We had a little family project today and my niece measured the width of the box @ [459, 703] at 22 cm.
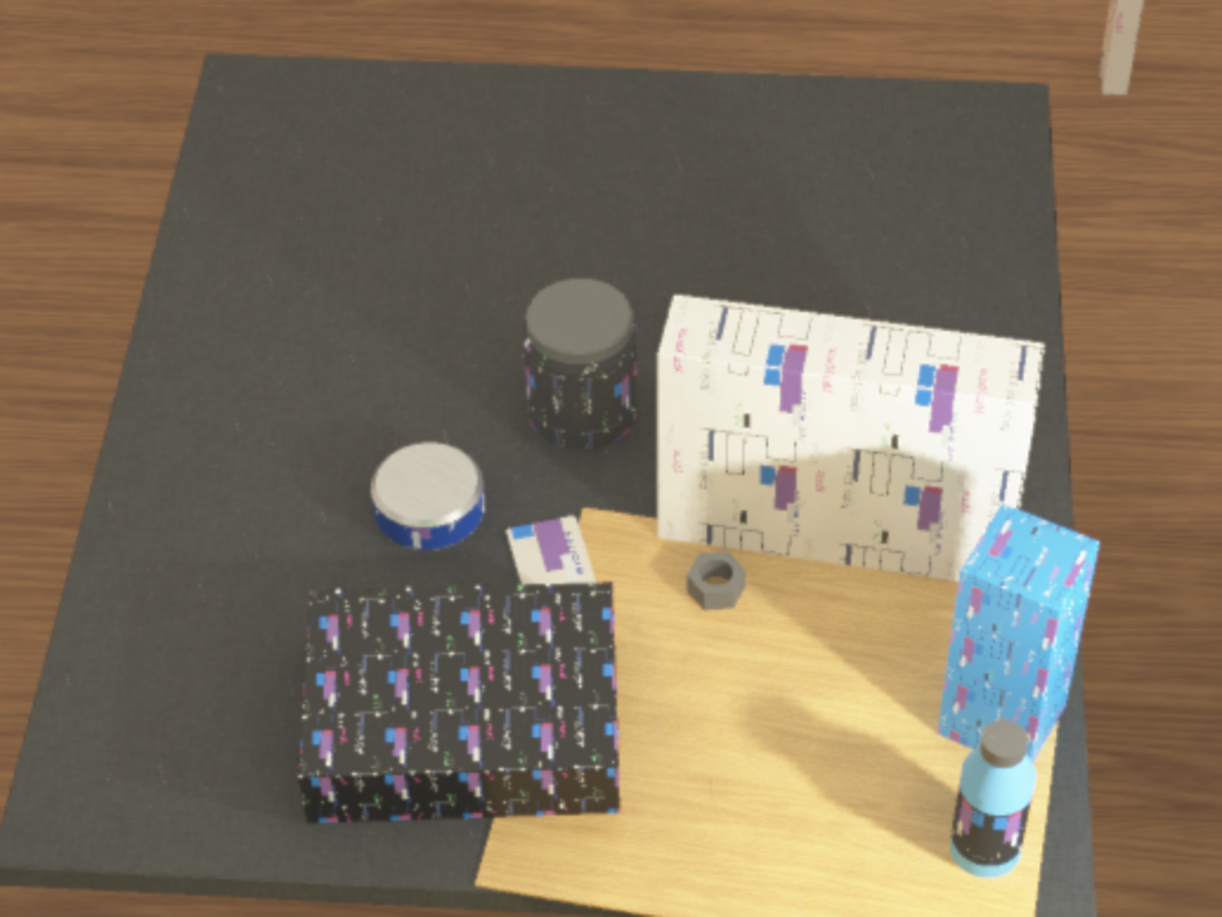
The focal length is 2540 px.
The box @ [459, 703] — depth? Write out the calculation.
True size = 22.0 cm (as stated)
Endpoints: (303, 707), (615, 697)
Size in pixels = sqrt((615 - 303)^2 + (707 - 697)^2) = 312 px
Distance from the camera = focal length * true size / size in pixels = 2540 * 22.0 / 312 = 179.1 cm
